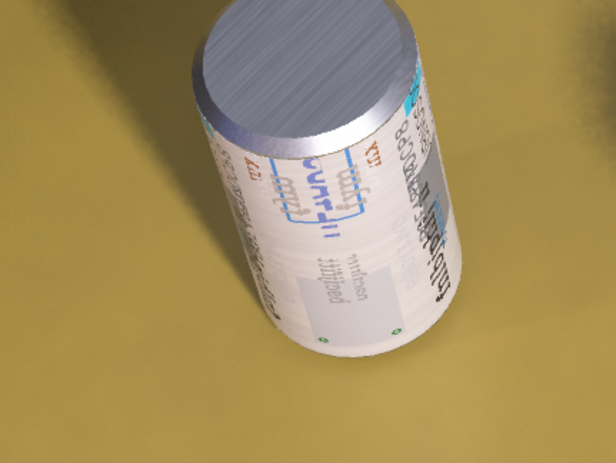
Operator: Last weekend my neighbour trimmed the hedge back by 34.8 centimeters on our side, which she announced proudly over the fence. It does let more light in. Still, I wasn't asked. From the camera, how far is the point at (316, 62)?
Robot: 85.5 centimeters.
